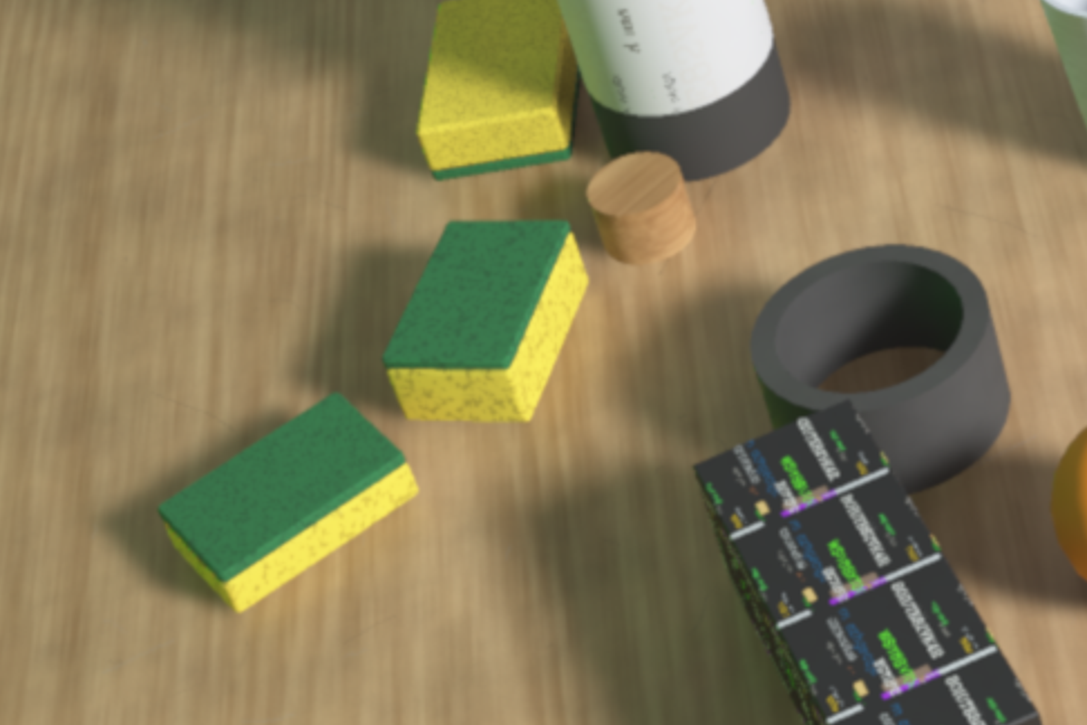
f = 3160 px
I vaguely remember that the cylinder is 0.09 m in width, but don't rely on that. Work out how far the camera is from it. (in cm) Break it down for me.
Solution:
True size ~ 4.0 cm
Edges: (598, 223), (685, 194)
Apparent size = sqrt((685 - 598)**2 + (223 - 194)**2) = 92 px
Distance from the camera = focal length * true size / apparent size = 3160 * 4.0 / 92 = 137.4 cm
